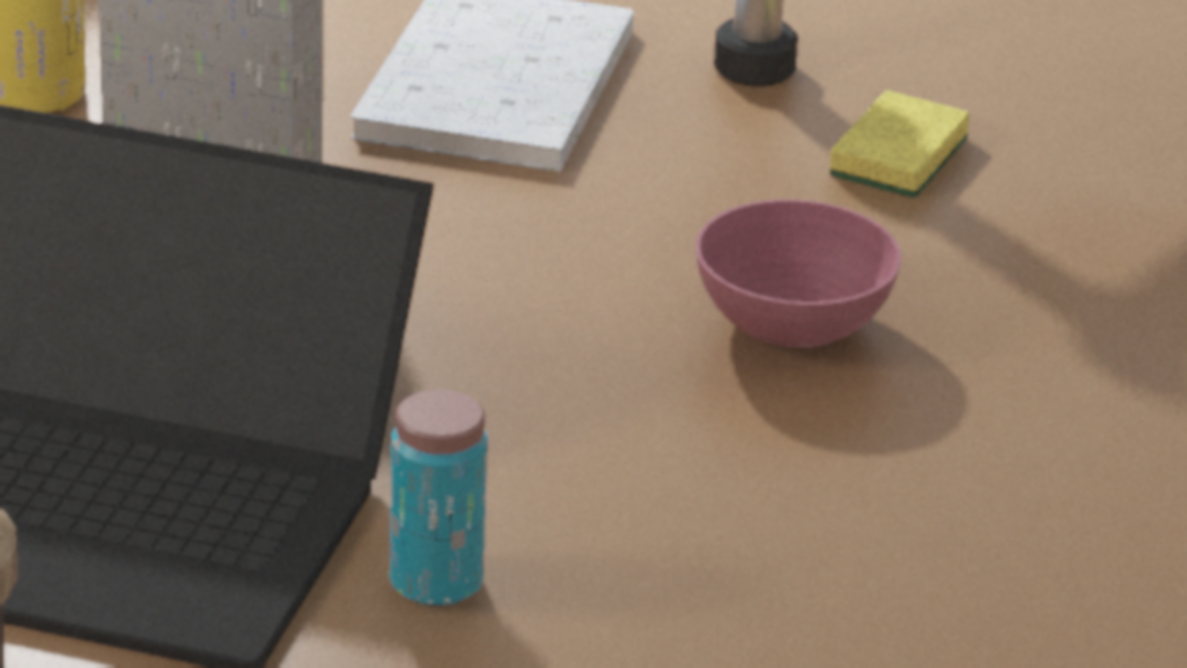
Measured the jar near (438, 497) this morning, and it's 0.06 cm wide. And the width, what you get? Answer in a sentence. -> 0.06 cm can't be right. It looks like about 0.06 metres.
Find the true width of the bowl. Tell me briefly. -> 0.15 metres or so.
